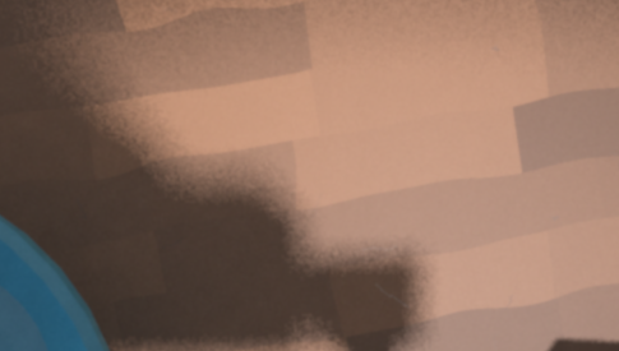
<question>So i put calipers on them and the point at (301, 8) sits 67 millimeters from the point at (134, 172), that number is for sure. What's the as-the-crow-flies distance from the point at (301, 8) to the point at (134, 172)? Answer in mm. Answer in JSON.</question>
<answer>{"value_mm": 67}</answer>
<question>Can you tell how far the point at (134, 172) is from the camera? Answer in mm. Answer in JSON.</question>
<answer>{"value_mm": 201}</answer>
